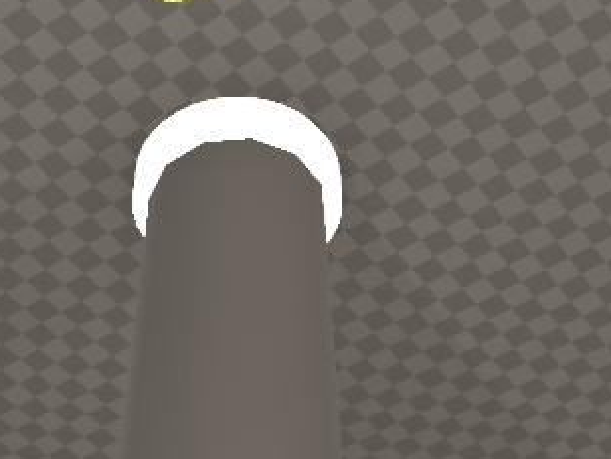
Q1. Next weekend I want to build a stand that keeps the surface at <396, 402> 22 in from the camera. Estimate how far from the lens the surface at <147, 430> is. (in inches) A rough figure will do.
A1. 17 in

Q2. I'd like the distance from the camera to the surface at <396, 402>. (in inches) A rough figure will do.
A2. 27 in

